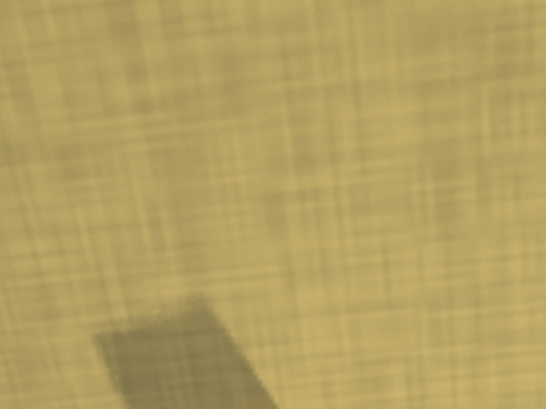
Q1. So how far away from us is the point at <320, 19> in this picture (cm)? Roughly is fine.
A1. 21 cm

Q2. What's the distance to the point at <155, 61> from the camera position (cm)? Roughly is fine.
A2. 21 cm

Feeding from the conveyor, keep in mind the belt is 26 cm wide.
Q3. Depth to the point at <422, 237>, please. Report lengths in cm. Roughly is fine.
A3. 22 cm

